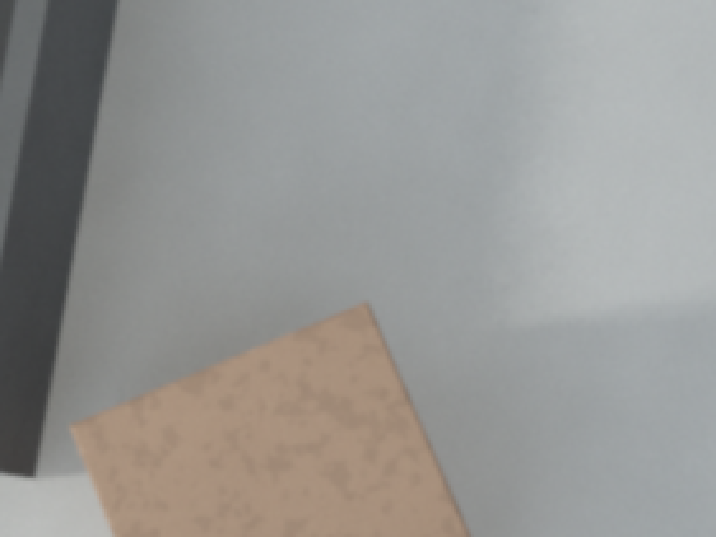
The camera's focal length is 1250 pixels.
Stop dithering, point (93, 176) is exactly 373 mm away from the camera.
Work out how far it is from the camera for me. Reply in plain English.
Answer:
373 mm from the camera.
